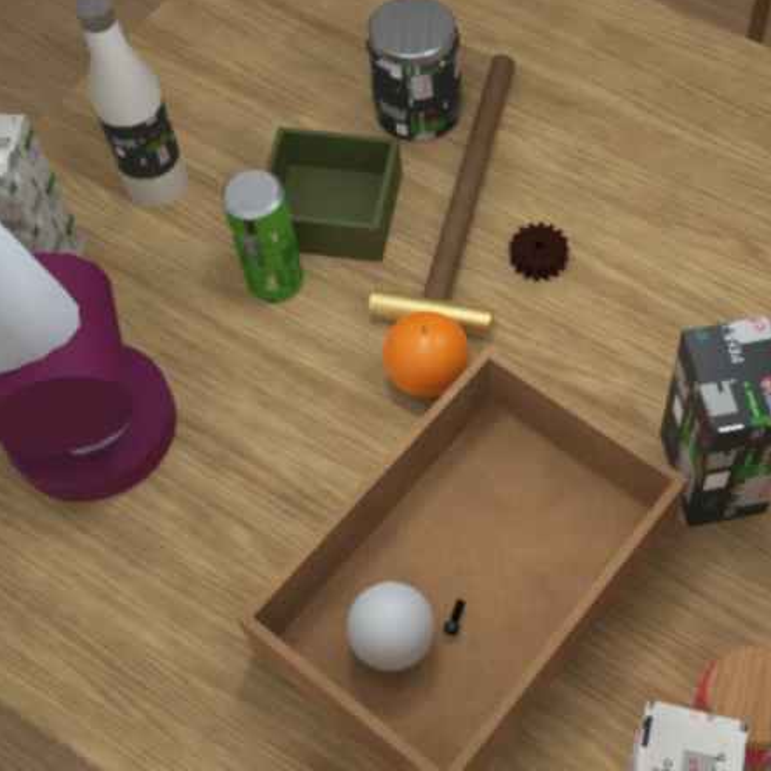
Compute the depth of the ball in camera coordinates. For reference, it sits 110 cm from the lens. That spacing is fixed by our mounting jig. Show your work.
Depth ≈ 110.0 cm (as stated)
Answer: 110.0 cm
